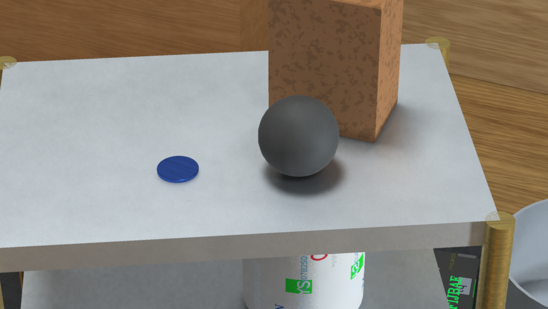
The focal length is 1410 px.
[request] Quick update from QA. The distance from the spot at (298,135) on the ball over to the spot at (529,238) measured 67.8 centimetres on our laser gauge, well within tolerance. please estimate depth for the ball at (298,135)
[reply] about 79.8 centimetres
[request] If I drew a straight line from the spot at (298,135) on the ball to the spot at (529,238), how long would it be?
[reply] 67.8 centimetres
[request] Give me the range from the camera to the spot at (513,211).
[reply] about 276.2 centimetres
